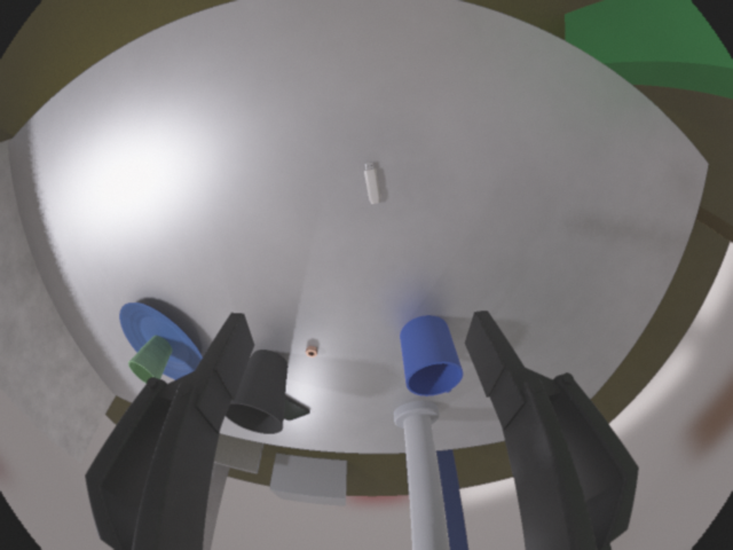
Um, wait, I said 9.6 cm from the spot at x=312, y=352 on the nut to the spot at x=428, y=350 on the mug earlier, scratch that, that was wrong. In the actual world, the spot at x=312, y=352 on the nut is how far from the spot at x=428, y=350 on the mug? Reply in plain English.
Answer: A straight line from the spot at x=312, y=352 on the nut to the spot at x=428, y=350 on the mug would be 17.8 cm long.
